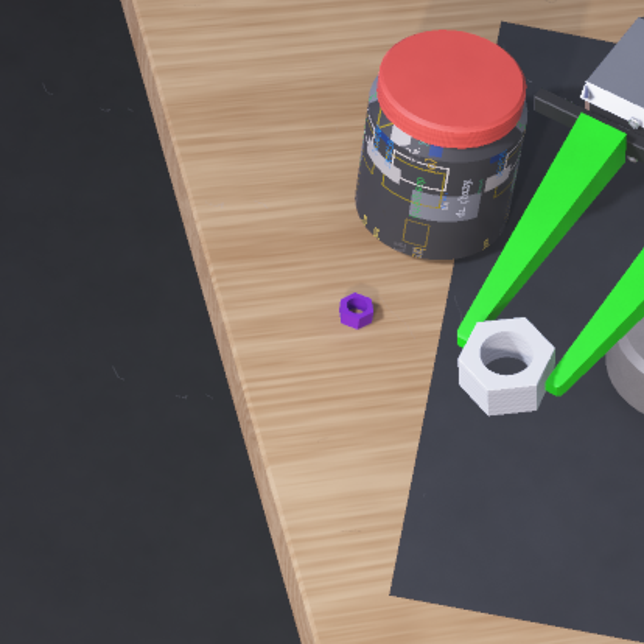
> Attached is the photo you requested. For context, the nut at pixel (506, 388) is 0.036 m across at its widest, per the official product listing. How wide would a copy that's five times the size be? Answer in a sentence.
That comes to 0.18 m.
